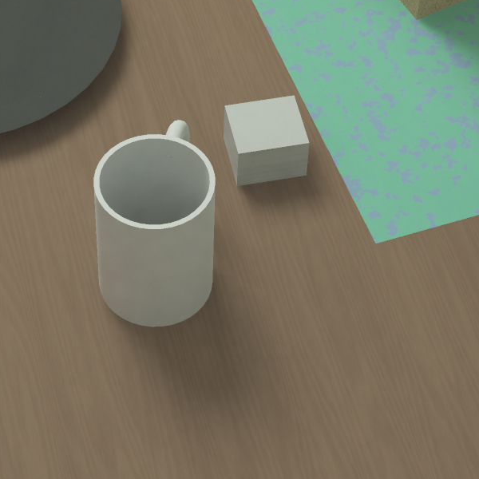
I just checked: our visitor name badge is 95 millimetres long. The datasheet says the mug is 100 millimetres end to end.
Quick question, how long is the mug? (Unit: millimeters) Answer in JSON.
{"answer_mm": 100}
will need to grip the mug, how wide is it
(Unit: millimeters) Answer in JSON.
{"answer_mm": 58}
